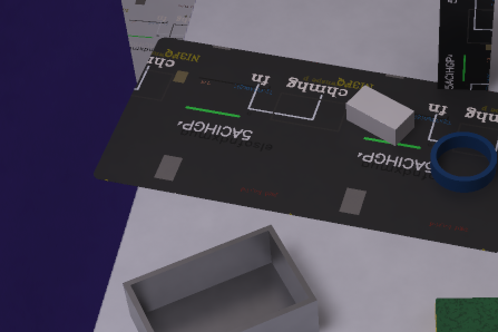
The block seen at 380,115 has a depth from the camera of 2.09 metres.
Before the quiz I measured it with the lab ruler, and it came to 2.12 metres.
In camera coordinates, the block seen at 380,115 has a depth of 2.12 metres.
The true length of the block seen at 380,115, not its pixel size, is 0.1 metres.
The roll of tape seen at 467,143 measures 0.09 metres across.
